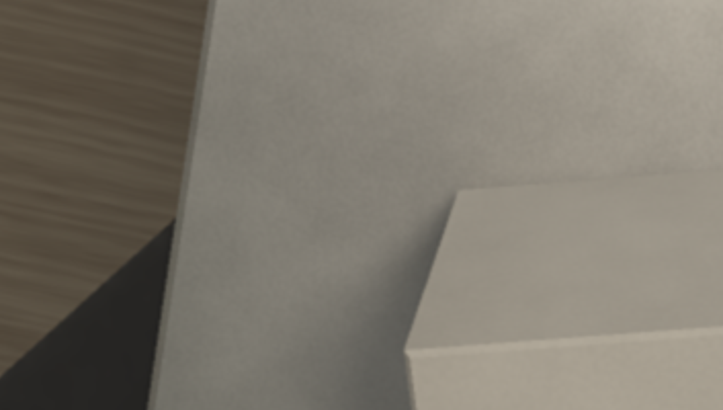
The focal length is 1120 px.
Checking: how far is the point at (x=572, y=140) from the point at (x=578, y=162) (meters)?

Going straight from the point at (x=572, y=140) to the point at (x=578, y=162) covers 0.005 metres.

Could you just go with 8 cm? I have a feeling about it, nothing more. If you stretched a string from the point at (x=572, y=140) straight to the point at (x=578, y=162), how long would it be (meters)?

The Euclidean distance from the point at (x=572, y=140) to the point at (x=578, y=162) measures 0.005 metres.

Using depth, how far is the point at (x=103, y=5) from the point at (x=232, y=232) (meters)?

Taking depth into account, the point at (x=103, y=5) and the point at (x=232, y=232) are 0.979 metres apart.

